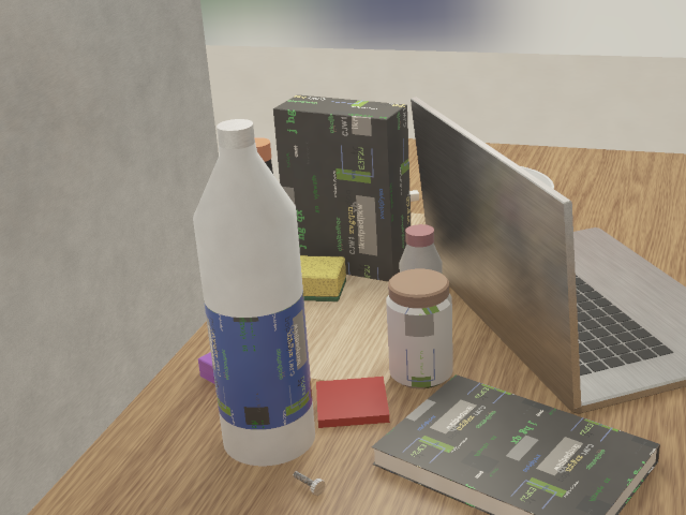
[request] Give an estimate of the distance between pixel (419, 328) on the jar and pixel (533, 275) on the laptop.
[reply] 12.1 centimeters
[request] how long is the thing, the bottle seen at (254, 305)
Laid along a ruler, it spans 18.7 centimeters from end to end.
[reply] 18.7 centimeters
